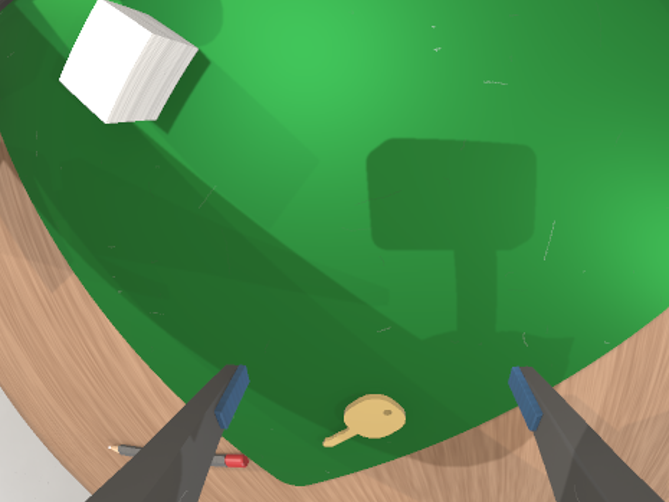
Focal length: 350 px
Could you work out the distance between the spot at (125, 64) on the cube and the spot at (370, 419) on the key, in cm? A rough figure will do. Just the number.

16

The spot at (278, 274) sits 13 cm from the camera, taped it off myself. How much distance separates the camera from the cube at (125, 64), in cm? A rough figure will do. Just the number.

8

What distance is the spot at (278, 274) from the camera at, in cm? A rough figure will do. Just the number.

13

